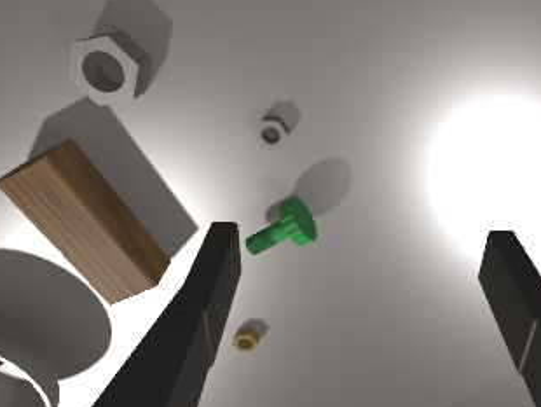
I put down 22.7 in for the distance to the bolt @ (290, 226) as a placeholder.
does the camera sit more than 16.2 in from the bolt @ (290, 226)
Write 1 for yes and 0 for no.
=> 0
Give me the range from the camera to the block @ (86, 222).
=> 10.6 in.
